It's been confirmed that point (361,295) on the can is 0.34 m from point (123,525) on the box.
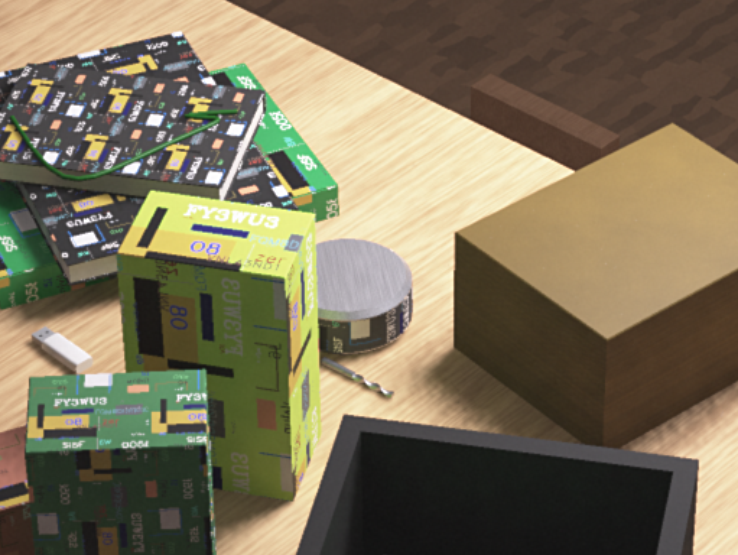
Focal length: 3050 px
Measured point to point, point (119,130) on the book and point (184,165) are 0.06 m apart.
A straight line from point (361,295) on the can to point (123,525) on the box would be 0.34 m long.
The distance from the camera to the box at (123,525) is 1.64 m.
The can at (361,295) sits 1.93 m from the camera.
